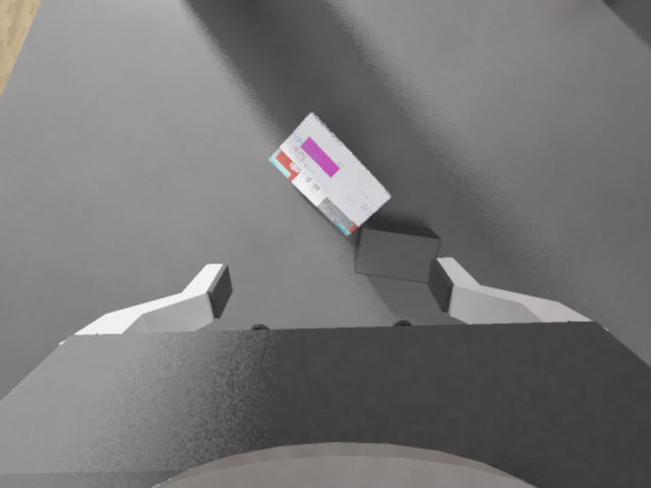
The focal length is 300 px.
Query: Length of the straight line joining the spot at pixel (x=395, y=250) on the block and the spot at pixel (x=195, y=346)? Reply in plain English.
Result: Between the spot at pixel (x=395, y=250) on the block and the spot at pixel (x=195, y=346), the distance is 6.9 inches.
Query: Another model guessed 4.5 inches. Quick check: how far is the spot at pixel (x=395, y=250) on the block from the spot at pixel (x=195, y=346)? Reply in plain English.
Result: A string stretched from the spot at pixel (x=395, y=250) on the block to the spot at pixel (x=195, y=346) would measure 6.9 inches.
